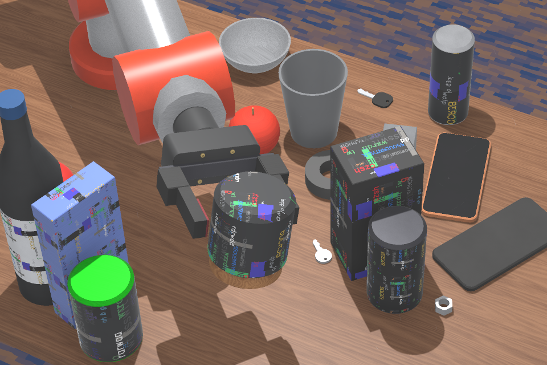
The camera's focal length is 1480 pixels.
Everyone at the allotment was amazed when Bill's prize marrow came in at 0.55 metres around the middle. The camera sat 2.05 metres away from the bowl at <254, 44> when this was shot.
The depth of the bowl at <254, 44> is 2.05 metres.
